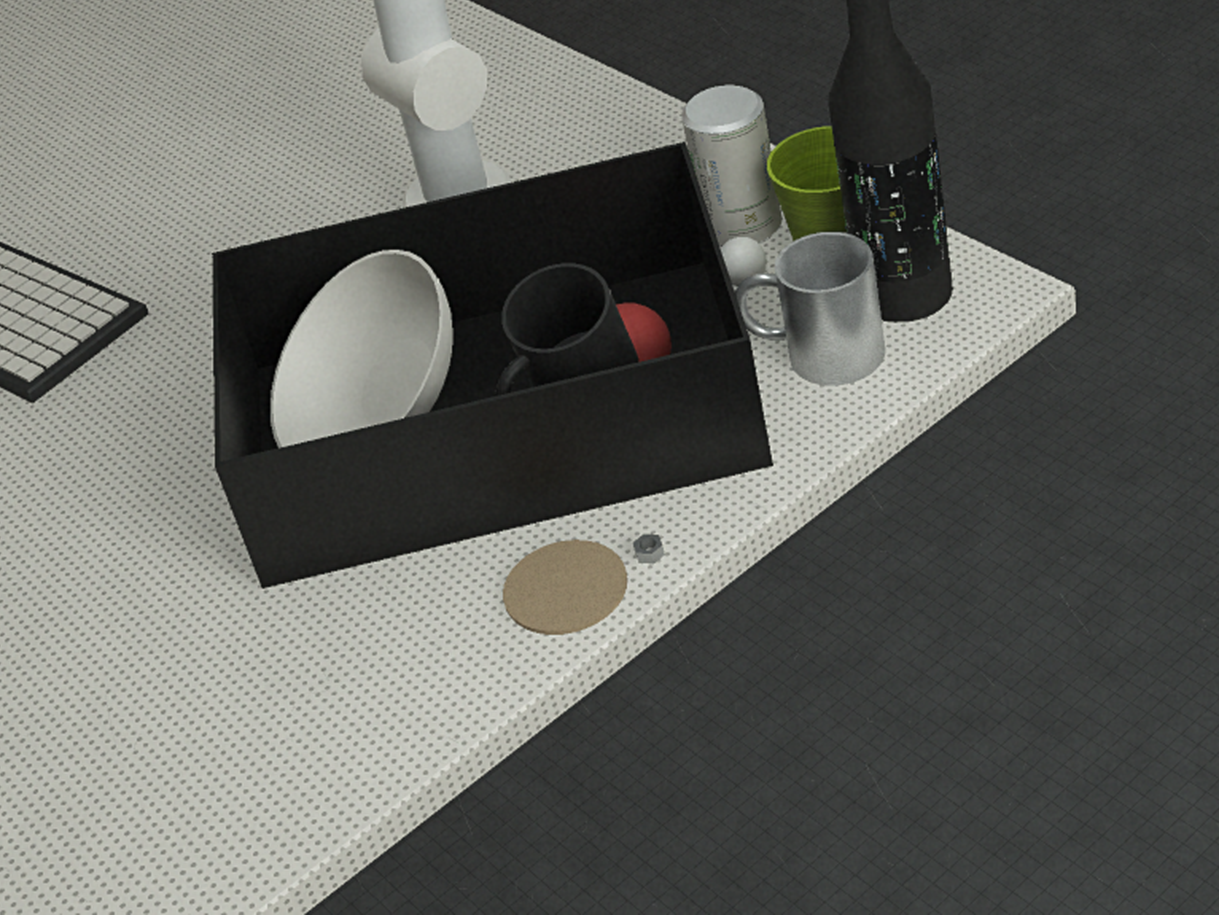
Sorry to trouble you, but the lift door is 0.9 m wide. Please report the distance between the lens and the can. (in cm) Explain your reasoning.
Actual span ≈ 5.9 cm
Opposite edges: (696, 173), (767, 158)
Span in the image = √((767 - 696)² + (173 - 158)²) = 73 px
Focal length ≈ 2260 px
Distance from the camera = focal length × actual span / span in the image = 2260 × 5.9 / 73 = 182.7 cm
